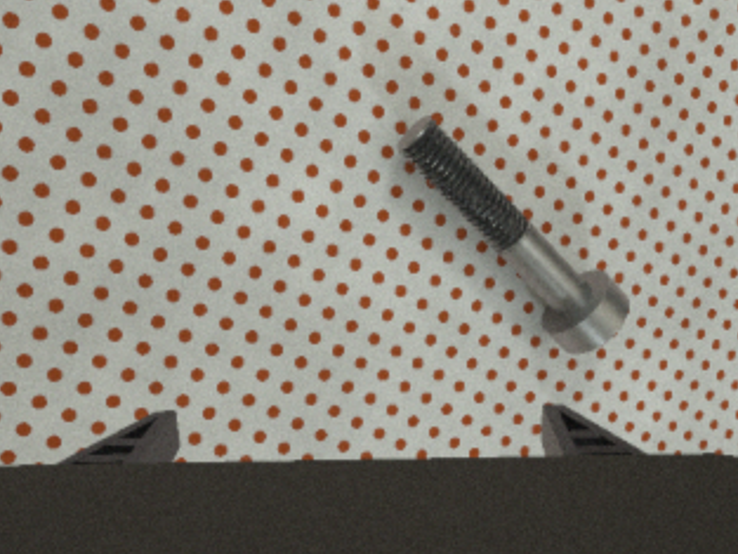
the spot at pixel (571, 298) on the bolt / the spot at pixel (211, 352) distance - 12.6 centimetres
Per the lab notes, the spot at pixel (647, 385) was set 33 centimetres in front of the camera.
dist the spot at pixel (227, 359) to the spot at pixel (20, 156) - 8.7 centimetres
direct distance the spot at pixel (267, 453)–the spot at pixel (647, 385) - 15.7 centimetres
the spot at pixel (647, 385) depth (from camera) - 33 centimetres
